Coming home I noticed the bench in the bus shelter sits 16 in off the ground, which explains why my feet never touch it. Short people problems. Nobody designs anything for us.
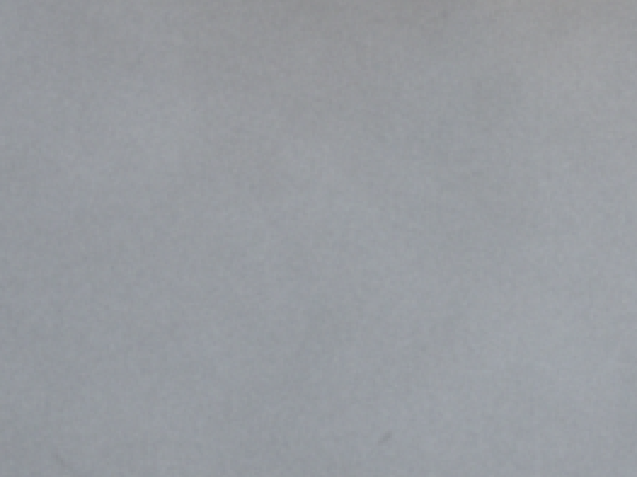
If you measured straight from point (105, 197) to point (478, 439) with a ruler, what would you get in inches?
1.9 in
